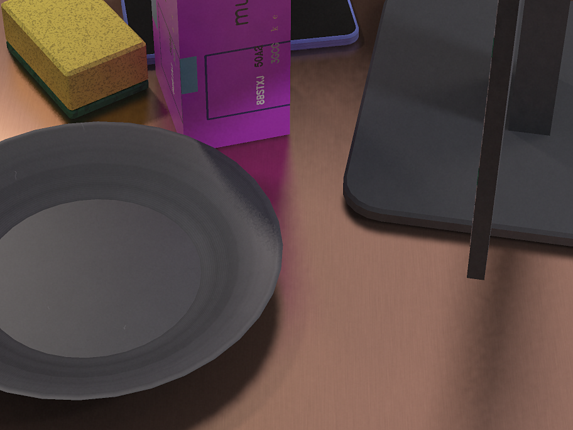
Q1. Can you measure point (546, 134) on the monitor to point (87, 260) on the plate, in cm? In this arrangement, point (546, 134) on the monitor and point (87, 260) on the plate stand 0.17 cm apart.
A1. I think there's been a mix-up: it looks like 28.3 cm, not 0.17 cm.

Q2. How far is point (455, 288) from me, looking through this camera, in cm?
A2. about 92 cm

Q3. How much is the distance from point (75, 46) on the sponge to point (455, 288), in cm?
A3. about 27.7 cm

